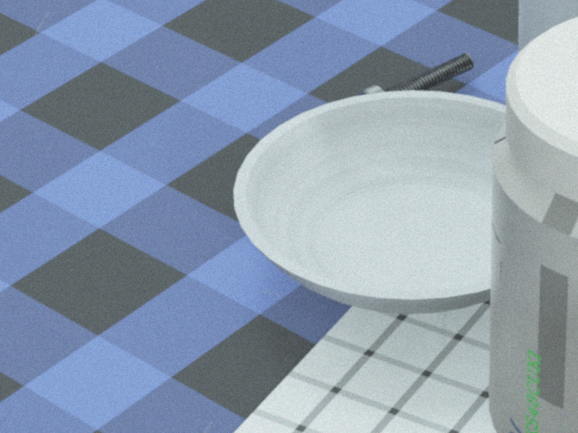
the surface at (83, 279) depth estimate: 644 mm
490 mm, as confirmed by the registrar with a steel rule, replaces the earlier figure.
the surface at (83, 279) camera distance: 490 mm
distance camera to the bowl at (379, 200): 501 mm
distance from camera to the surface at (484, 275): 481 mm
